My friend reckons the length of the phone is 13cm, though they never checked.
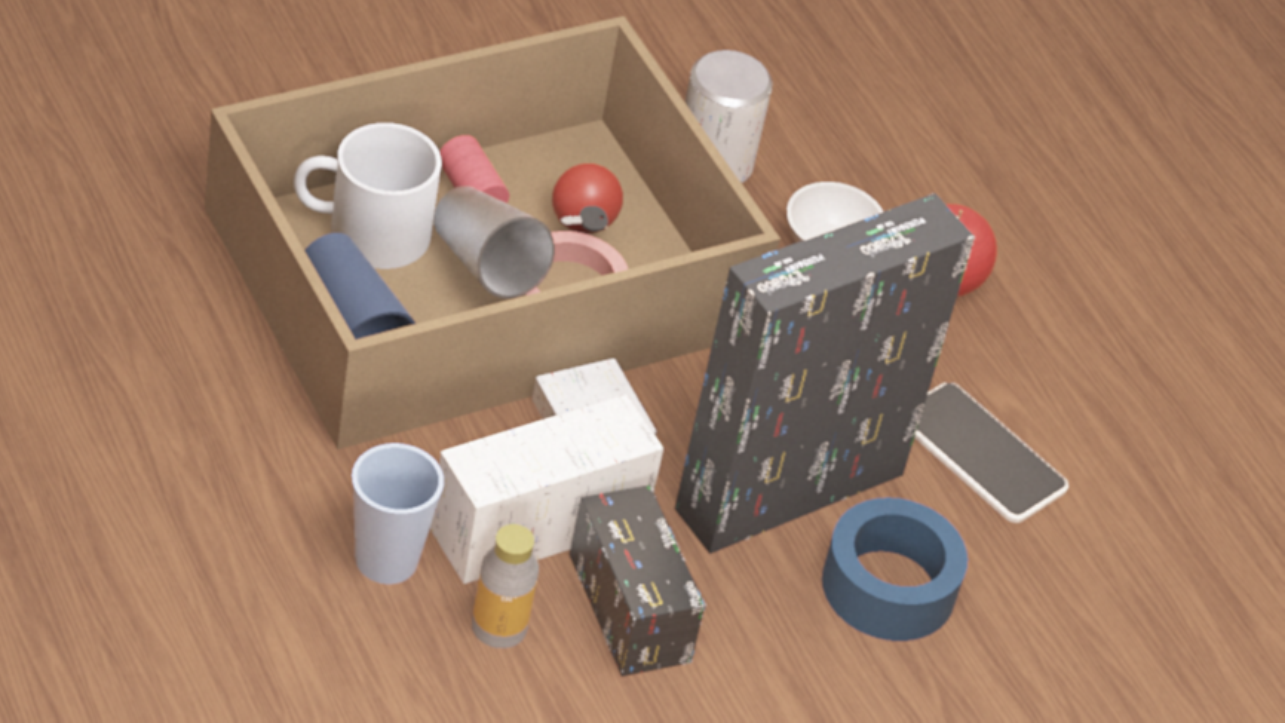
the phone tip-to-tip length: 14cm
